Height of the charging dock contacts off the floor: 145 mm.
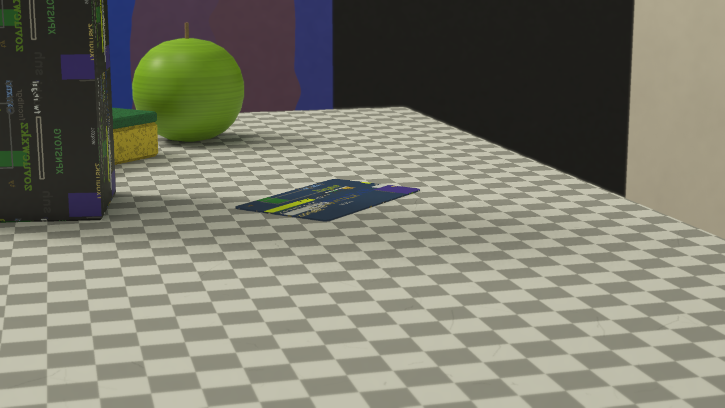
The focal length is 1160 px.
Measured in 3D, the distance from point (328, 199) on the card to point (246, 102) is 644 mm.
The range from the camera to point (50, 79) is 508 mm.
